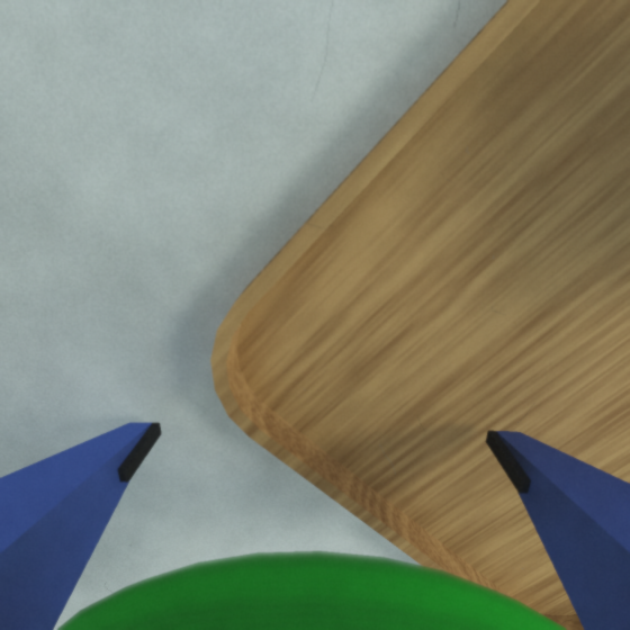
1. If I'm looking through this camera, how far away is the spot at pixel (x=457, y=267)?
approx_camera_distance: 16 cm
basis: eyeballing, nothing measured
8.9 cm.
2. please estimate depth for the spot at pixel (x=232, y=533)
12.5 cm.
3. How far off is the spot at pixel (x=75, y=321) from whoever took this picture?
9.8 cm.
